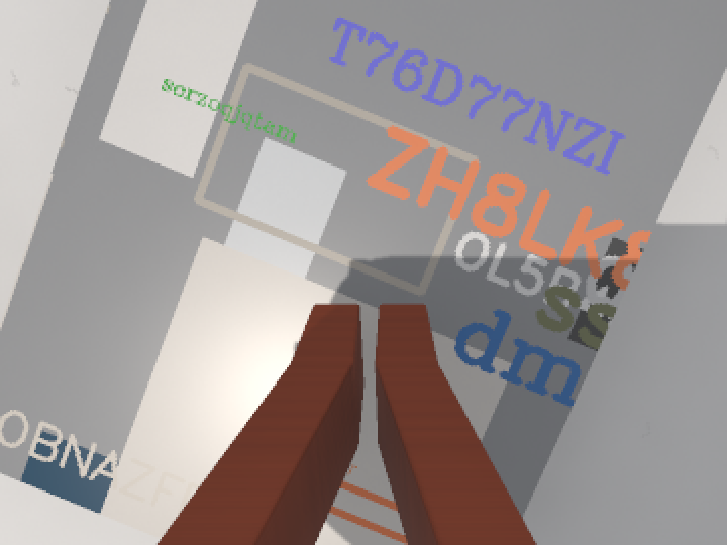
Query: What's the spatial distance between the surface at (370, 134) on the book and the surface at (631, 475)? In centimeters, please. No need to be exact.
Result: 11
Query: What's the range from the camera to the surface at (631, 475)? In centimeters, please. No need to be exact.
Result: 19
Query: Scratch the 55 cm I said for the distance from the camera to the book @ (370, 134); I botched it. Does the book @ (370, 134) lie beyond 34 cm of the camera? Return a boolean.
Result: false
